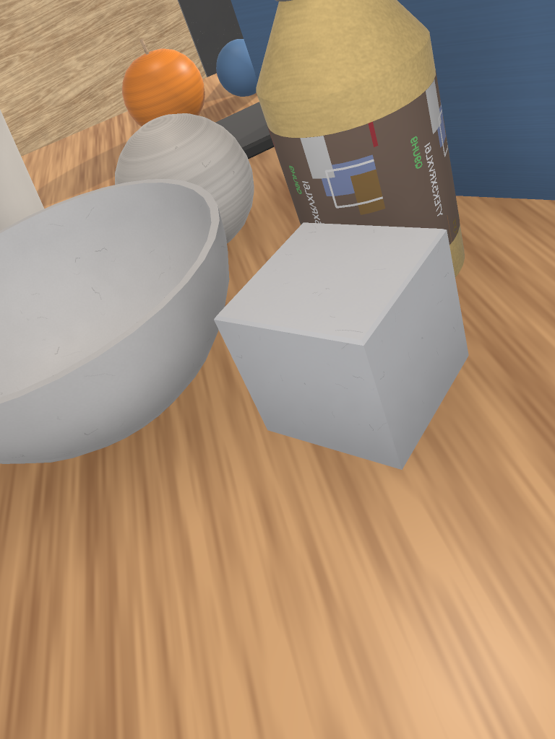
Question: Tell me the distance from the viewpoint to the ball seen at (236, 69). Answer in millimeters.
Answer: 471 mm.

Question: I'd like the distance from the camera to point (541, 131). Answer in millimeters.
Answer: 249 mm.

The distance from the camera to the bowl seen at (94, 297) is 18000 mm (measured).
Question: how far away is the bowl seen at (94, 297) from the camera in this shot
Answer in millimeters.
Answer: Roughly 294 mm. The 18000 mm figure must have the wrong number or unit.

